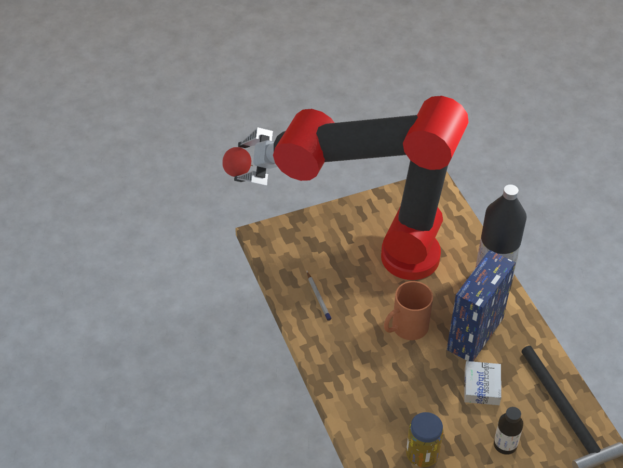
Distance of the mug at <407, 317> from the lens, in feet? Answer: Around 8.1 ft.
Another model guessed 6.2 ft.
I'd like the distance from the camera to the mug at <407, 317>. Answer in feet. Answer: Estimated at 8.1 ft.
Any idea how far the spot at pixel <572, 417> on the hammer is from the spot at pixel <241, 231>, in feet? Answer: Just about 2.9 ft.
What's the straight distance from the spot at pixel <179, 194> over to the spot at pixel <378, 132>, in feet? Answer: About 5.9 ft.
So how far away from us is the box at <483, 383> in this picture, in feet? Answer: 7.9 ft from the camera.
